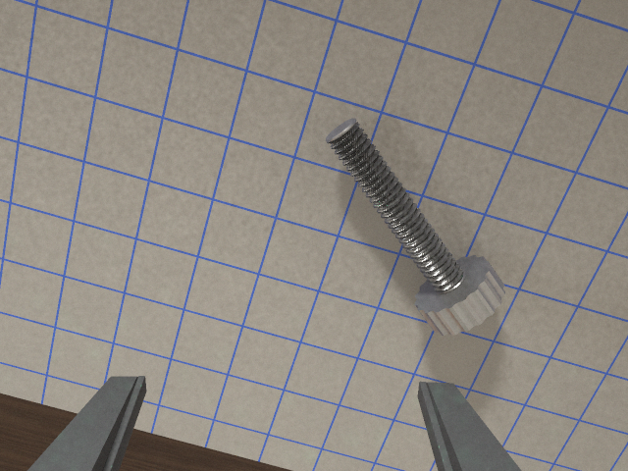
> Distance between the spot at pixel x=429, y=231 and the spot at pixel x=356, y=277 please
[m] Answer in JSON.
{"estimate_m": 0.051}
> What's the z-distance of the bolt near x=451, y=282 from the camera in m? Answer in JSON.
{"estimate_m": 0.283}
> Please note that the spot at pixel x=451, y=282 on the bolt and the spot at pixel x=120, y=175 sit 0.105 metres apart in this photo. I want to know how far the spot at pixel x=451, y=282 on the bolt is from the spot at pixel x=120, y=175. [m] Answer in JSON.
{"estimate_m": 0.105}
